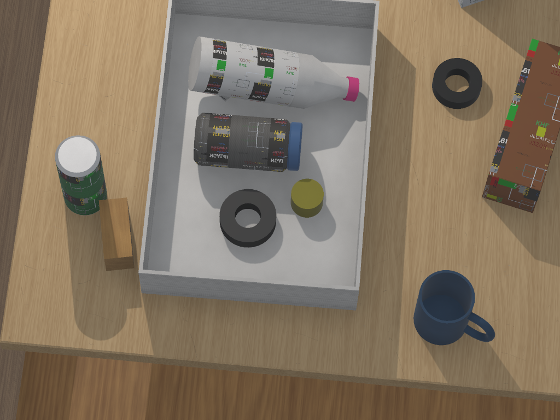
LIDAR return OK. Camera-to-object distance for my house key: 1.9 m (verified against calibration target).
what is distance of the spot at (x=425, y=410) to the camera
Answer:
3.37 m
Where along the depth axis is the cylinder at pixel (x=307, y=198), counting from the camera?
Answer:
2.53 m
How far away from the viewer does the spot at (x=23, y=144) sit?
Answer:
3.16 m
